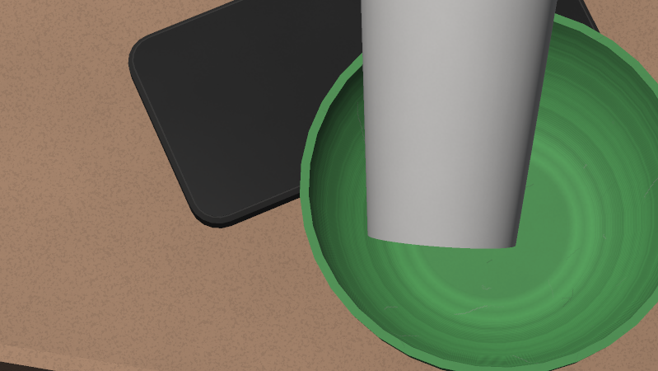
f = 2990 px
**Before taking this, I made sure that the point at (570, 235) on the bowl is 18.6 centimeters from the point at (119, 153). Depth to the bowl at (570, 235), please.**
119.2 centimeters

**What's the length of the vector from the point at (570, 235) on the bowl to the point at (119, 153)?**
18.6 centimeters

